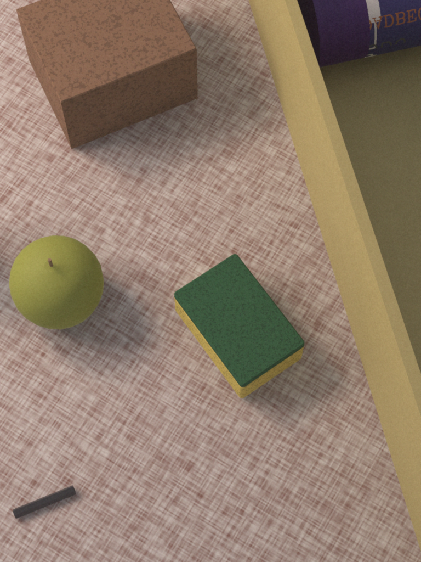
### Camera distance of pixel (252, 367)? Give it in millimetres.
833 mm, roughly.

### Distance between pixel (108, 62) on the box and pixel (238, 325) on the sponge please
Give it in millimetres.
Roughly 220 mm in a straight line.

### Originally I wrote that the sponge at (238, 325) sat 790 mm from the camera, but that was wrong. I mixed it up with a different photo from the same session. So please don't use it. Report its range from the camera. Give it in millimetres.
845 mm from the camera.

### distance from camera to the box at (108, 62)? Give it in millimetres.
Somewhere near 883 mm.

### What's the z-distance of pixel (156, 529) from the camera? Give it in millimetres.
Roughly 824 mm.

